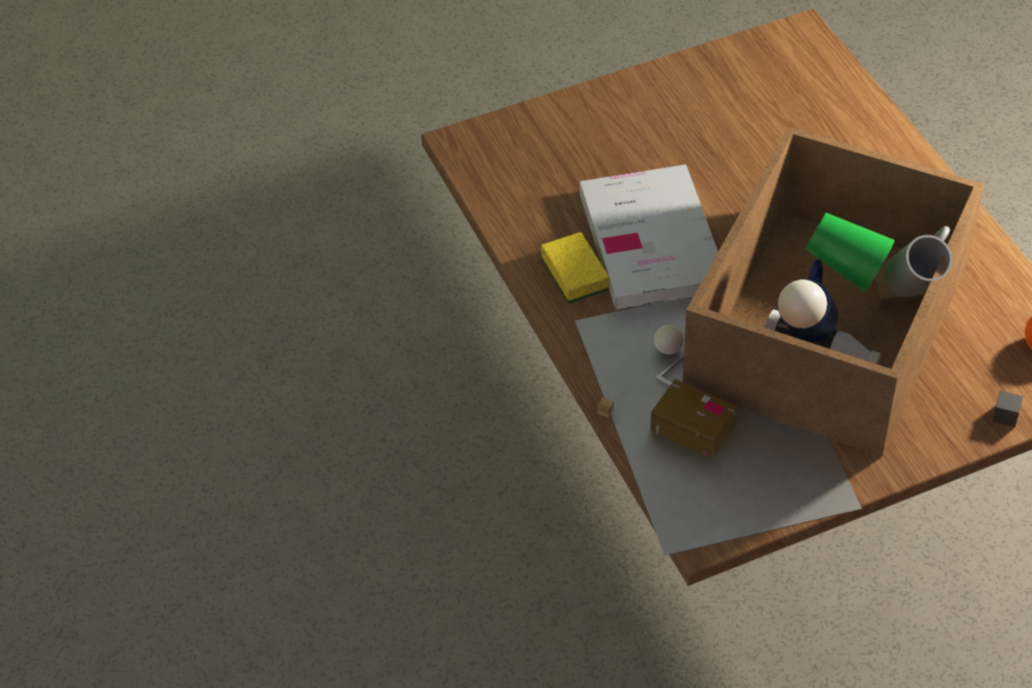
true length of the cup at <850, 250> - 0.1 meters
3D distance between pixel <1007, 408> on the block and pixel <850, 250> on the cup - 0.3 meters
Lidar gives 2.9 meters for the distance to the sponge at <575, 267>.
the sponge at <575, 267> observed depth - 2.9 meters
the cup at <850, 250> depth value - 2.7 meters
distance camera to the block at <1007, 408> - 2.7 meters
